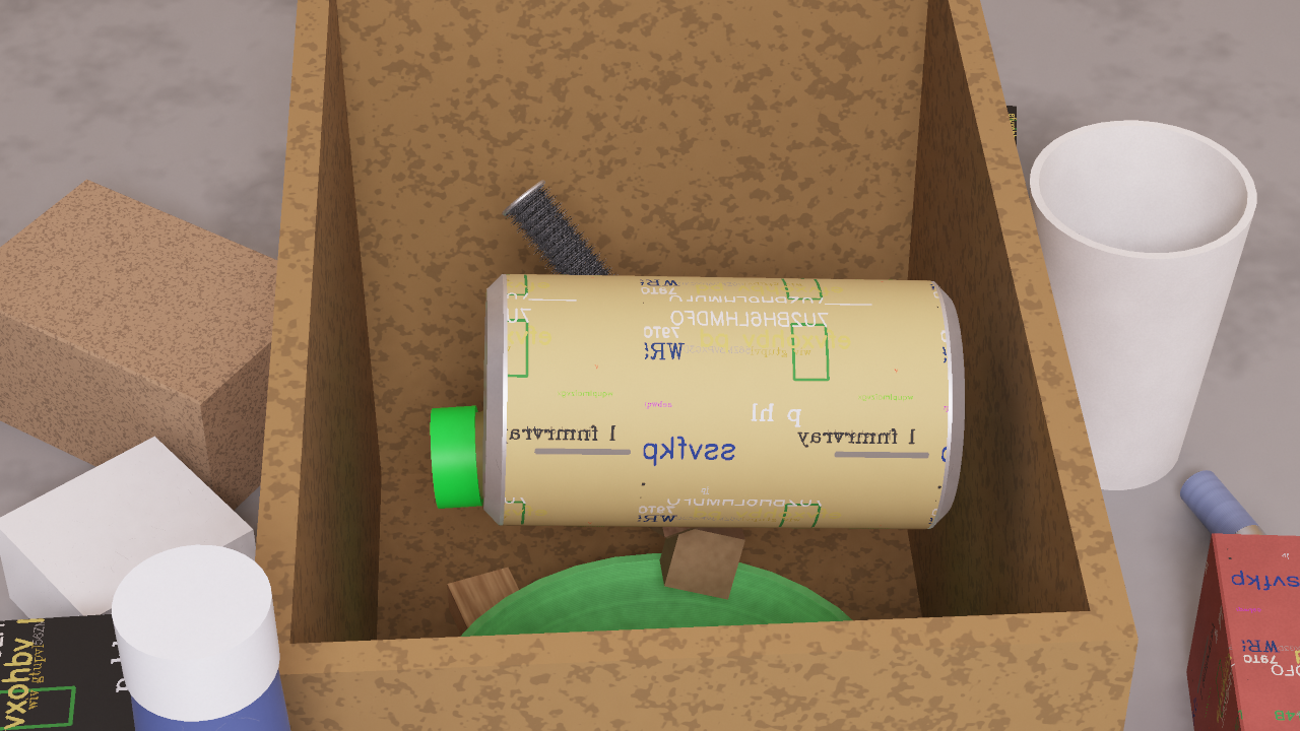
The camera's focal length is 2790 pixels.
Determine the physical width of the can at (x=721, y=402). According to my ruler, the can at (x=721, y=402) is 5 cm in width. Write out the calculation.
True size = 5.0 cm (as stated)
So the width is 5.0 cm.
